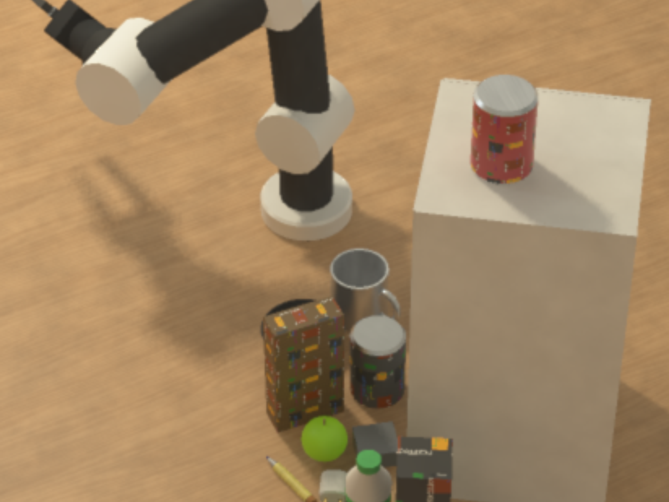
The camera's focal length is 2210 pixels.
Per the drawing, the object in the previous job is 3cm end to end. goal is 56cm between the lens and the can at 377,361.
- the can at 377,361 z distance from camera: 290cm
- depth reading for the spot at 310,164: 311cm
